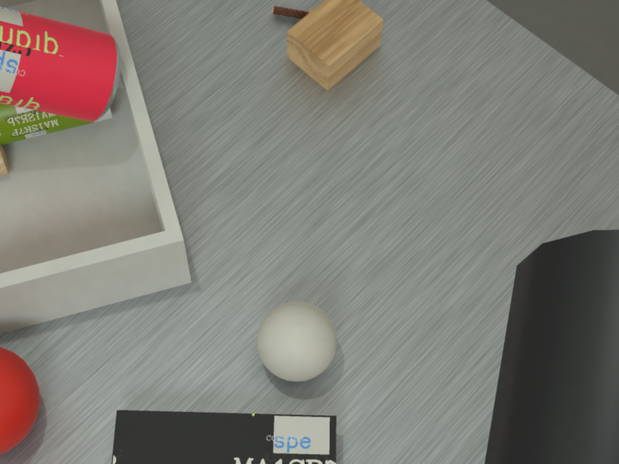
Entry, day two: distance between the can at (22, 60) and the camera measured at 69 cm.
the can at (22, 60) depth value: 69 cm
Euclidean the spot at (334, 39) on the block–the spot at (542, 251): 52.5 cm
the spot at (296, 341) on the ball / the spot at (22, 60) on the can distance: 24.8 cm
